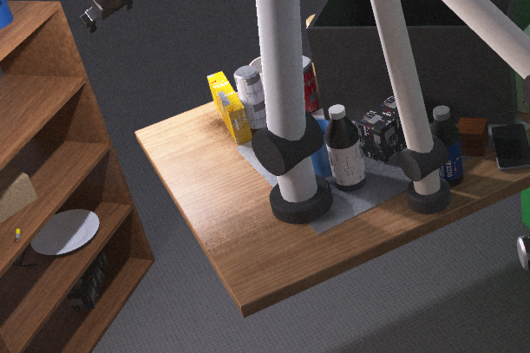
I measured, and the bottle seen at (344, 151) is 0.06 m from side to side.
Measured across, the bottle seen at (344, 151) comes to 0.06 m.
